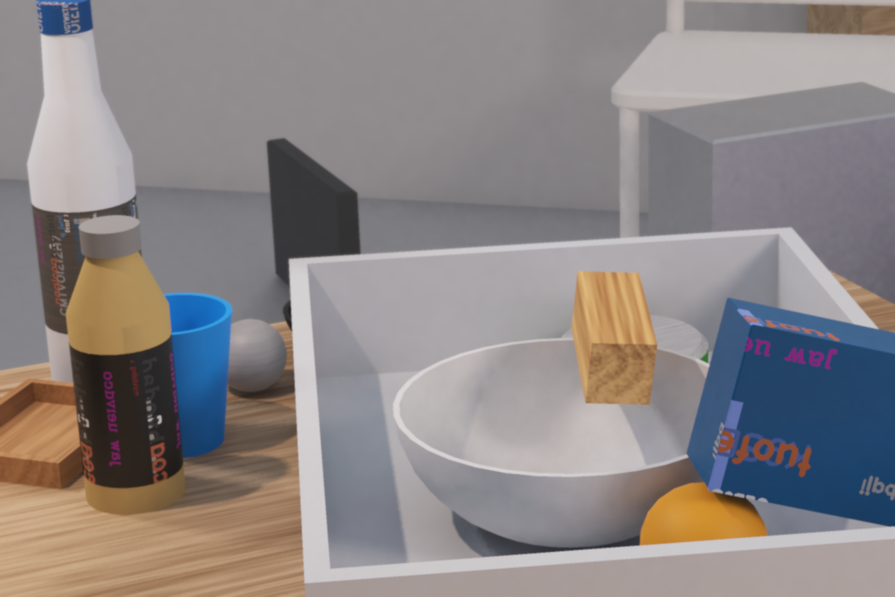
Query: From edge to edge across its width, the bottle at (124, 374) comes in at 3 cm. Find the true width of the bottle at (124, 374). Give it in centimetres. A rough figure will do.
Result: 3
